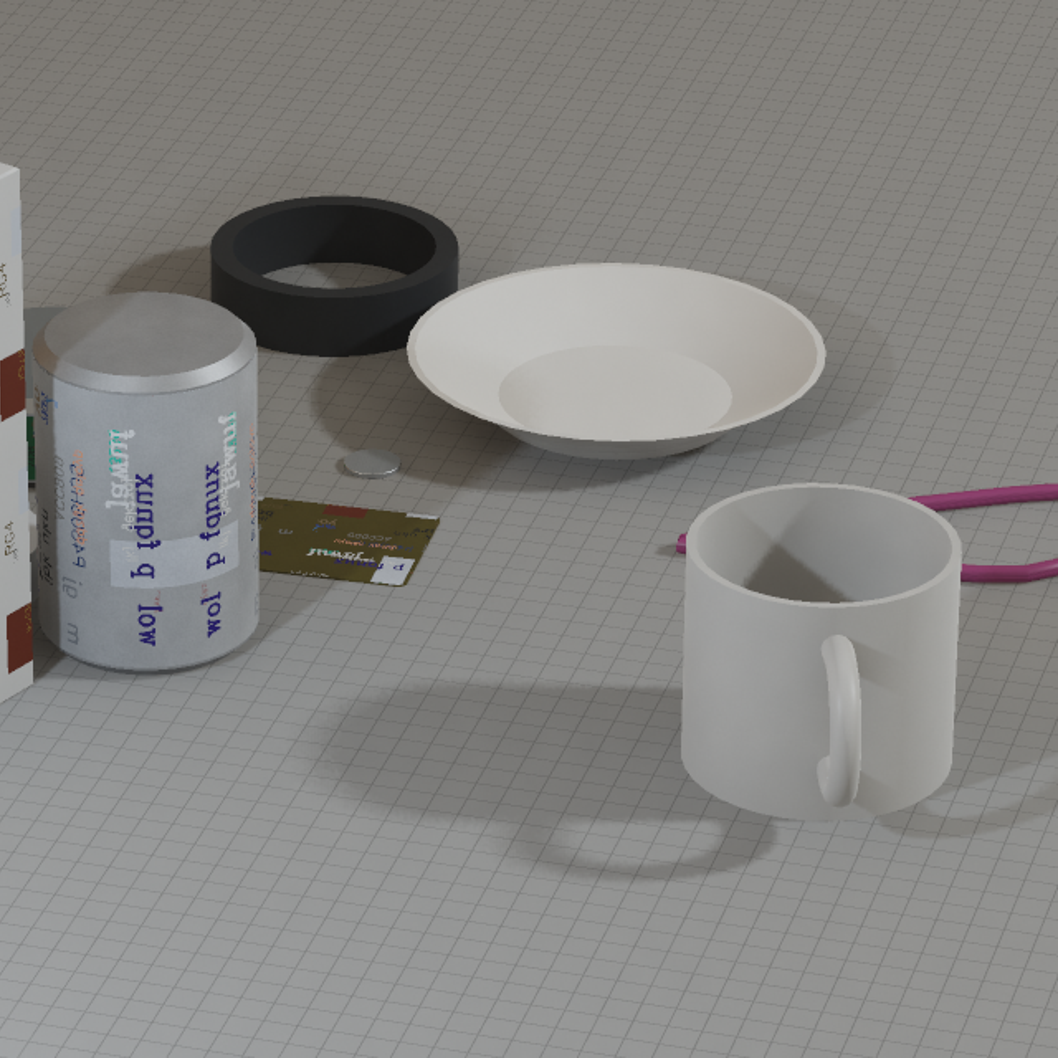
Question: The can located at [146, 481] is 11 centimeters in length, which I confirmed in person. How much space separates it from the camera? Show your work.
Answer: Real span = 11.0 cm (as stated)
Opposite edges: (142, 292), (152, 672)
Apparent span = sqrt((152 - 142)**2 + (672 - 292)**2) = 380 px
Focal length ~ 6340 px
Depth = focal length * real span / apparent span = 6340 * 11.0 / 380 = 183.5 cm
